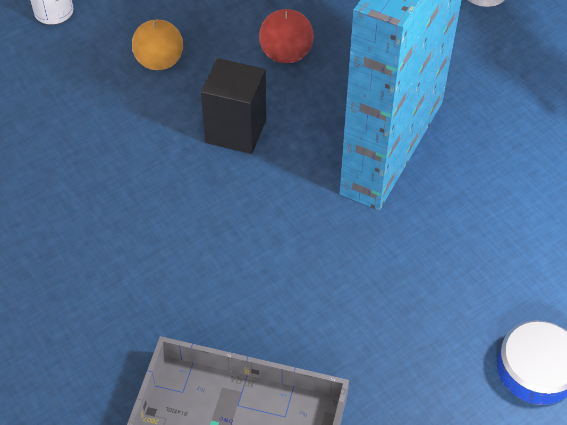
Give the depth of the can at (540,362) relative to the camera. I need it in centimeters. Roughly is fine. I'd estimate 107 cm.
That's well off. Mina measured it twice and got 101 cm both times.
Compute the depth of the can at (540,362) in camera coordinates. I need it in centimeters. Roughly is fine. The depth is 101 cm.
